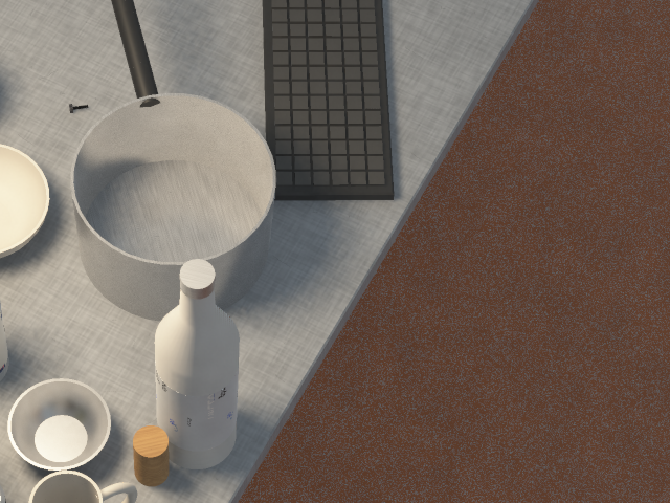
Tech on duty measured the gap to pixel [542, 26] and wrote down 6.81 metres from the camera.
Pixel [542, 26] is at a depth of 6.81 metres.
